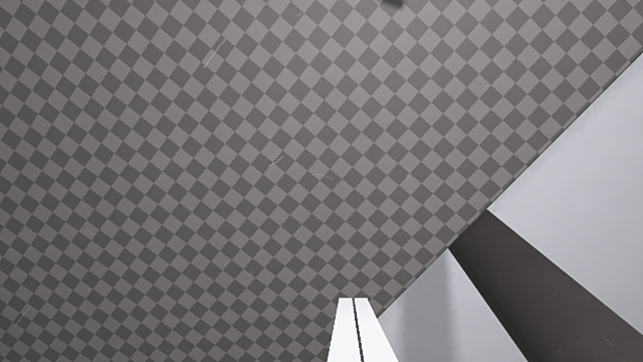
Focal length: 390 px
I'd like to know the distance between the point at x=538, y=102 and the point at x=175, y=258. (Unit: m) 0.268 meters
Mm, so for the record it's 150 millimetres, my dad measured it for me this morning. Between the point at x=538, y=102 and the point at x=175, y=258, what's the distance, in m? 0.15 meters
